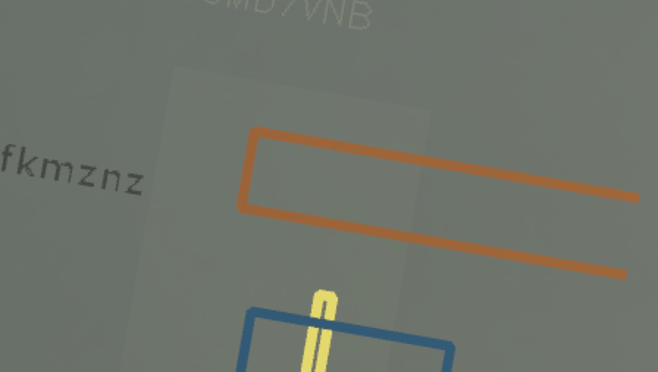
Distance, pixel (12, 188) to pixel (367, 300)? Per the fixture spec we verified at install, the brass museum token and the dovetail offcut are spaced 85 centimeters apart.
around 5.6 centimeters
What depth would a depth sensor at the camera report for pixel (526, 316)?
around 27.1 centimeters
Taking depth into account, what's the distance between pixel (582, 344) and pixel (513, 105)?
around 3.7 centimeters
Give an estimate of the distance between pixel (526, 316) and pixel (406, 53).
around 4.3 centimeters
